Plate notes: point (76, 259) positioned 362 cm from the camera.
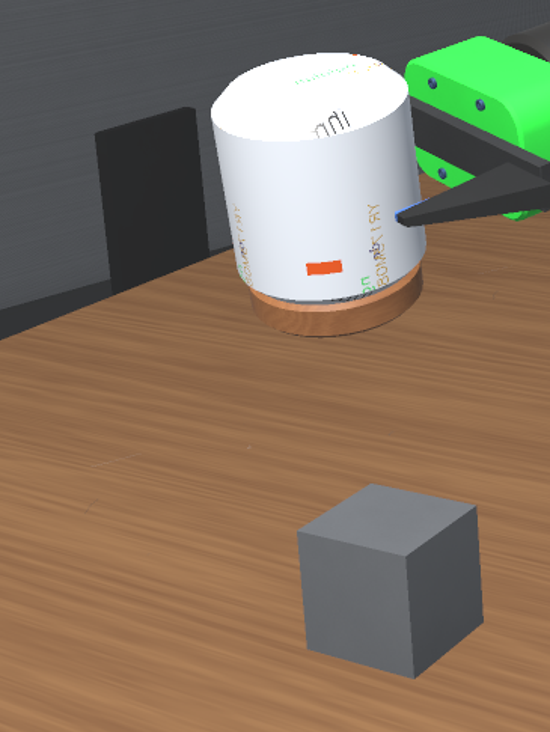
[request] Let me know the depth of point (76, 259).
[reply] 362 cm
